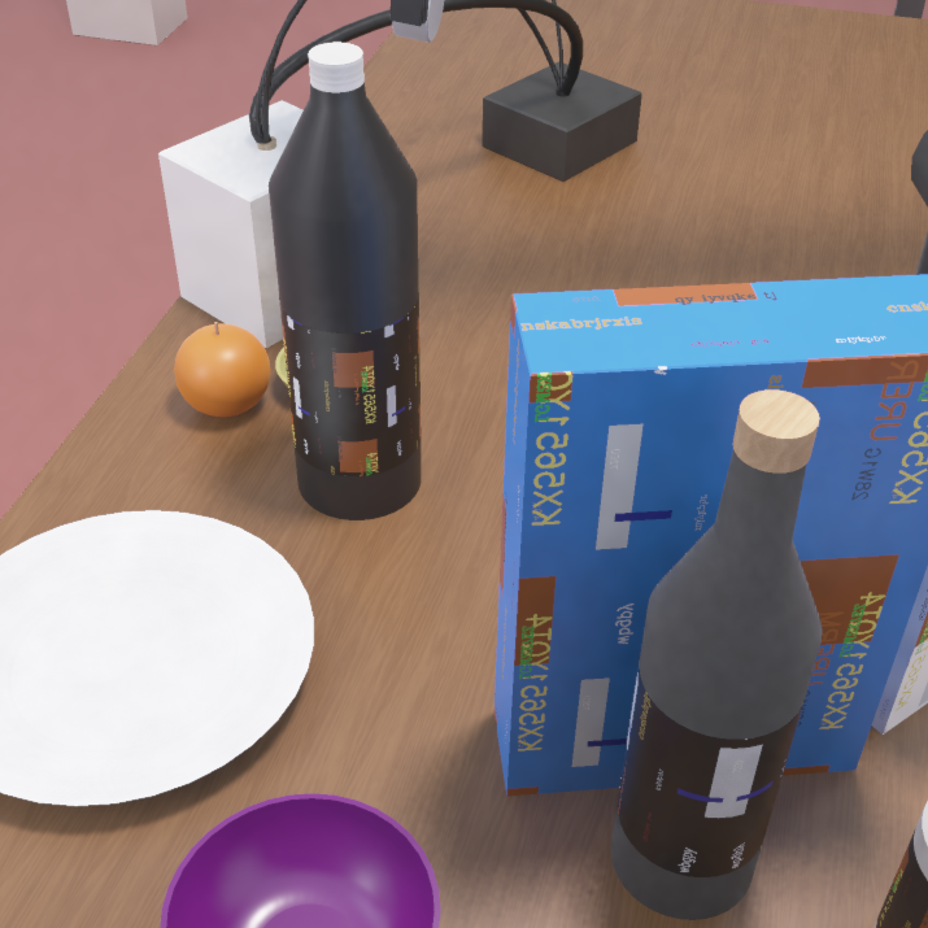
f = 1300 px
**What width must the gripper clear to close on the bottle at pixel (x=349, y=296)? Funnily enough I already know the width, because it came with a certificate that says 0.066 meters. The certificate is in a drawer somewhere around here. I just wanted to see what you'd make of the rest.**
0.066 meters.

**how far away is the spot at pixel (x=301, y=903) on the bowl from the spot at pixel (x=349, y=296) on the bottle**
0.267 meters.

